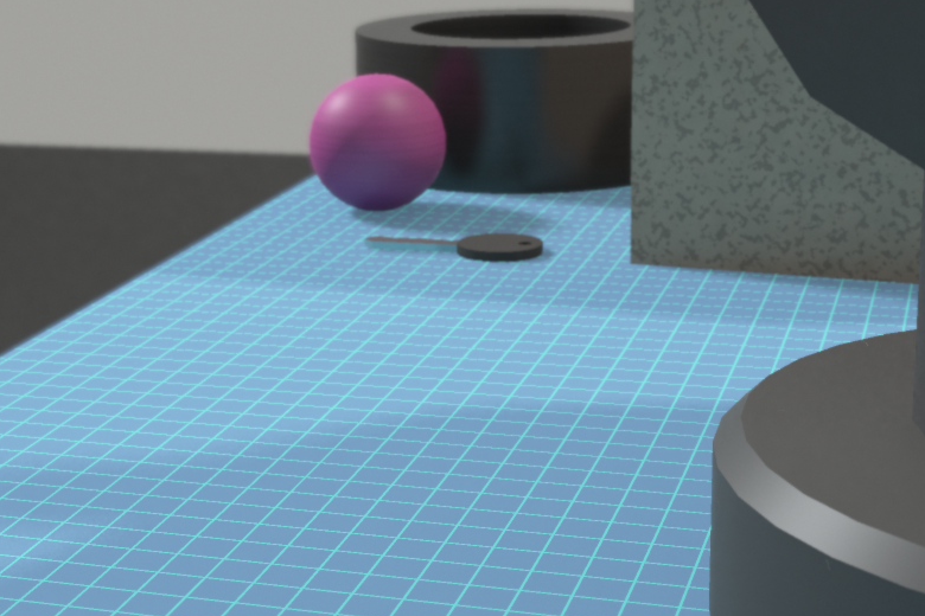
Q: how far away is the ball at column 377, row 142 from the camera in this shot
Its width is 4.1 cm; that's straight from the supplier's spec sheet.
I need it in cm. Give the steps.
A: Real size = 4.1 cm (from the question)
Edge pixels: (310, 143), (445, 143)
Size in the image = 445 − 310 = 135 px
Focal length ≈ 1970 px
Depth = focal length × real size ÷ size in the image = 1970 × 4.1 ÷ 135 = 59.8 cm
